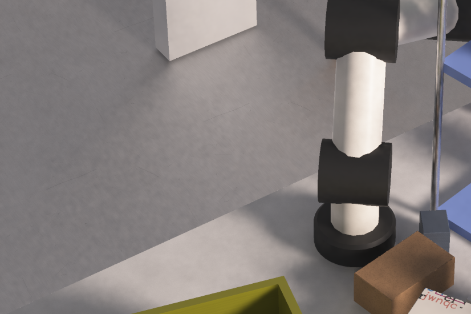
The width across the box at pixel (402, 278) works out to 0.06 m.
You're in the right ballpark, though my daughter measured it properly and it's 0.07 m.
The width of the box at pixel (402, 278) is 0.07 m.
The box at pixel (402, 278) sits 2.53 m from the camera.
